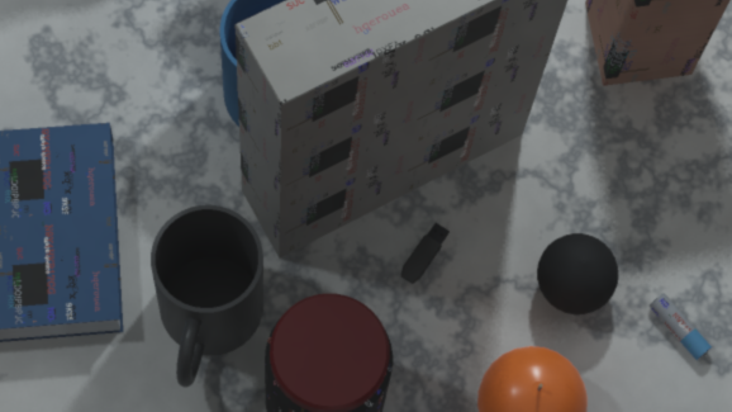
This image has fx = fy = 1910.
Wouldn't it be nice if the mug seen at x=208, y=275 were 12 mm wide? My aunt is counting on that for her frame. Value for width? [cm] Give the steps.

Distance from the camera ≈ 123.7 cm
Edges: (159, 303), (262, 282)
Apparent span = √((262 - 159)² + (303 - 282)²) = 105 px
Real span = distance from the camera × apparent span / focal length = 123.7 × 105 / 1910 = 6.8 cm
